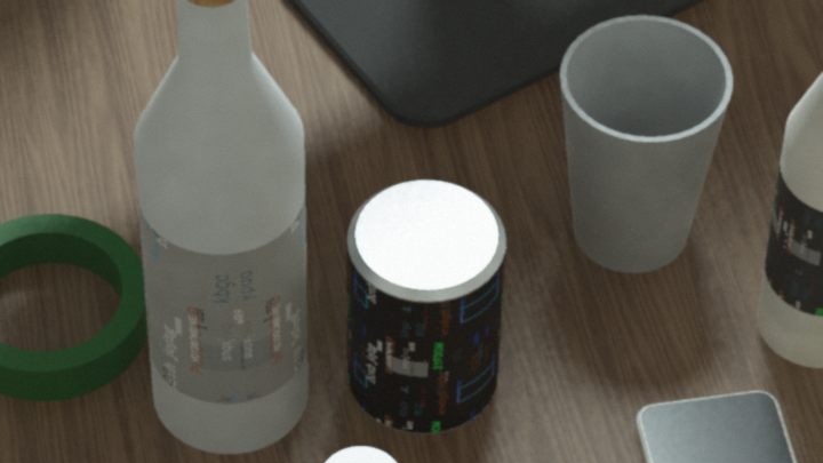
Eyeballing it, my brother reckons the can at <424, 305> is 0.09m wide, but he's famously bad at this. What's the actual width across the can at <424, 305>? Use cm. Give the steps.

Depth: about 154.7 cm
Endpoints: (348, 307), (501, 307)
Span in the image = 501 - 348 = 153 px
Focal length: about 3290 px
Physical span = depth * span in the image / focal length = 154.7 * 153 / 3290 = 7.2 cm
